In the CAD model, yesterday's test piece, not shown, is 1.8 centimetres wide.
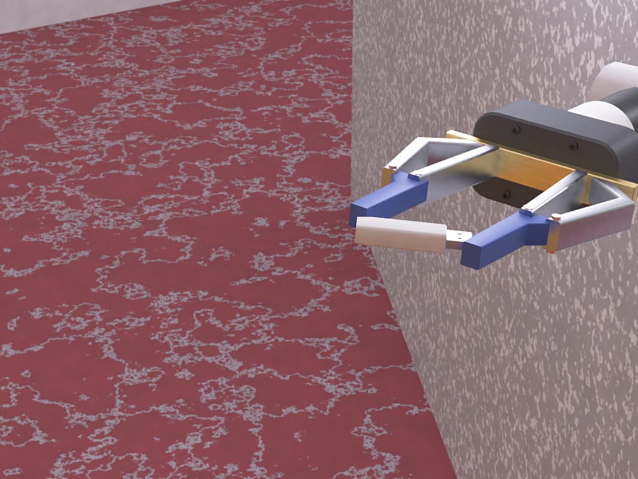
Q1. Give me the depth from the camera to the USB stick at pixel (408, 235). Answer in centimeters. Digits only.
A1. 60.3

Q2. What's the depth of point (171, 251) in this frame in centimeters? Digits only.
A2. 264.2

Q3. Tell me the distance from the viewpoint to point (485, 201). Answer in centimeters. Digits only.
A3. 167.7

